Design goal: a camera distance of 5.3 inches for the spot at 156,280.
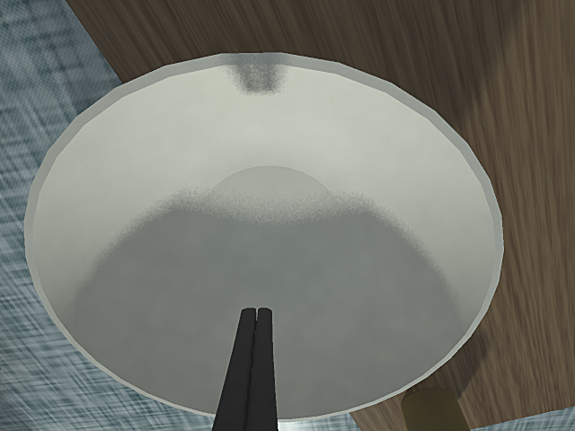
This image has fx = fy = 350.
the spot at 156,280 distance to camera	7.3 inches
